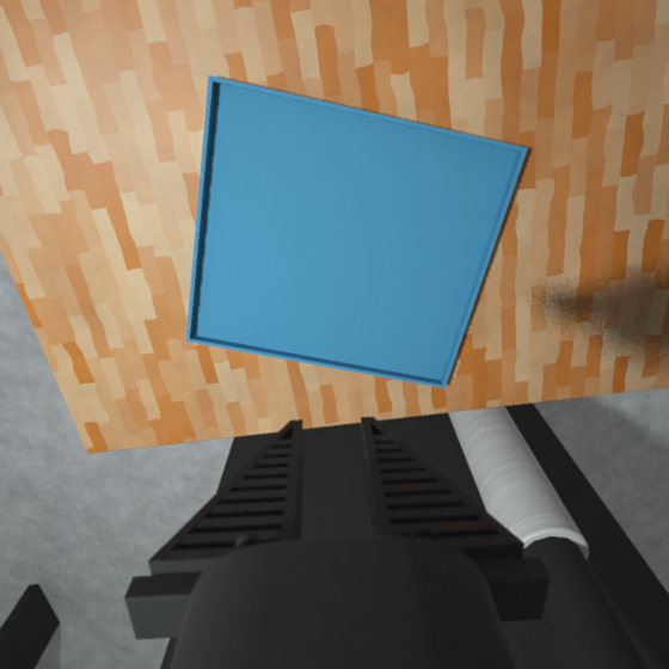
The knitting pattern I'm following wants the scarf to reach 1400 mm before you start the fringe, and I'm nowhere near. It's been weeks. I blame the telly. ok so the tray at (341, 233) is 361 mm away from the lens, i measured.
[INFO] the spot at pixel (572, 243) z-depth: 367 mm
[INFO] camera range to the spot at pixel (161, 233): 364 mm
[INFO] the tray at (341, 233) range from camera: 361 mm
